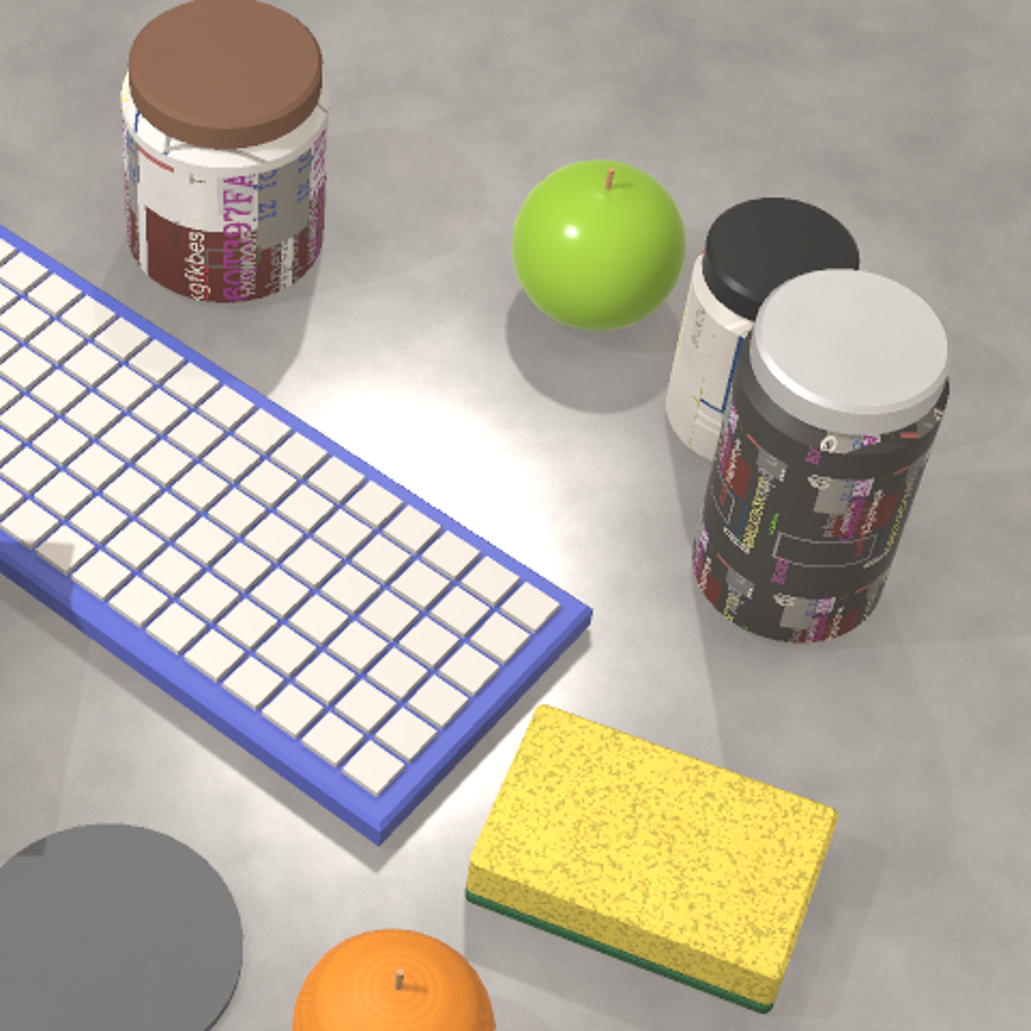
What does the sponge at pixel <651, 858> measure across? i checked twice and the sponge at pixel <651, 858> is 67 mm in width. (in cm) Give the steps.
Real size ≈ 6.7 cm (given)
There's nothing to calculate: the width is 6.7 cm.
